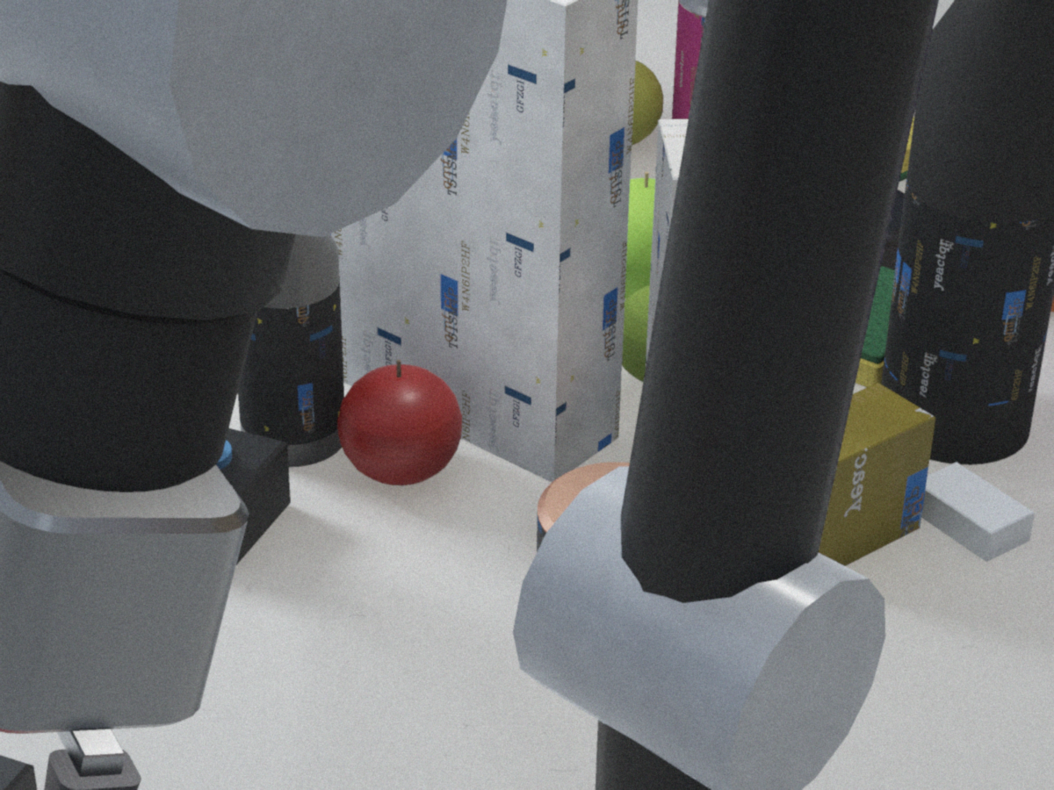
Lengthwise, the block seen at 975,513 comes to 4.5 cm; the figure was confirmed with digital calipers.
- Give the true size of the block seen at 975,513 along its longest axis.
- 4.5 cm
